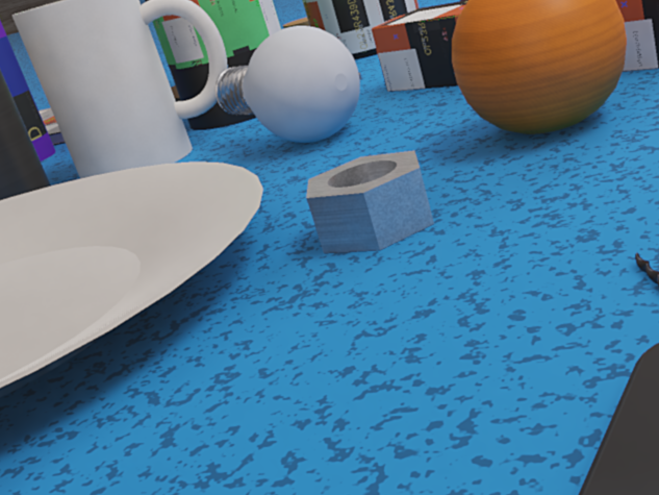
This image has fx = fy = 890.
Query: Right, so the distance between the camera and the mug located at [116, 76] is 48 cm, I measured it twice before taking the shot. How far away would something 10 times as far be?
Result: 480 cm
